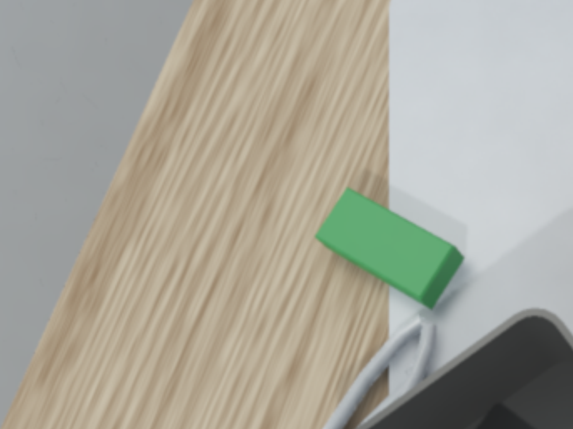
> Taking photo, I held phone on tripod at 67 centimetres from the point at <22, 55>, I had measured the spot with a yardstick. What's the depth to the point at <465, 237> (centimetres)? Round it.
42 centimetres from the camera.
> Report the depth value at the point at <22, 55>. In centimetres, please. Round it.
According to the information above, 67 centimetres.
